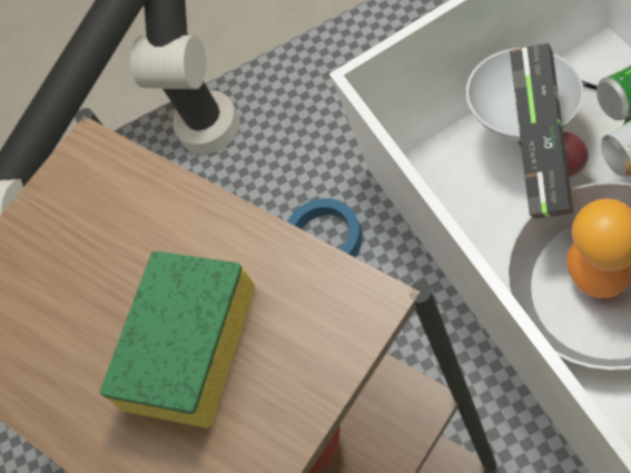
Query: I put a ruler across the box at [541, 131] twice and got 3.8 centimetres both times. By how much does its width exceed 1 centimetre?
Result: It works out to 2.8 centimetres.
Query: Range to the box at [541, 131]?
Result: Along the camera's viewing axis, the box at [541, 131] is 90.9 centimetres out.
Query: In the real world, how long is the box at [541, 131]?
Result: The true length of the box at [541, 131], not its pixel size, is 16 centimetres.
